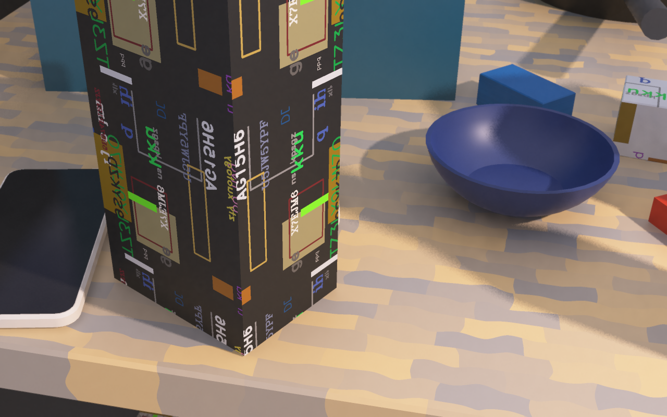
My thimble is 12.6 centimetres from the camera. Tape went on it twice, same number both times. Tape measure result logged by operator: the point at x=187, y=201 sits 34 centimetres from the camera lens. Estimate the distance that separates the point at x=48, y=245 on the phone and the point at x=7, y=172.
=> Approx. 9.4 centimetres
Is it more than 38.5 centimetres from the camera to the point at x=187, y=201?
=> No
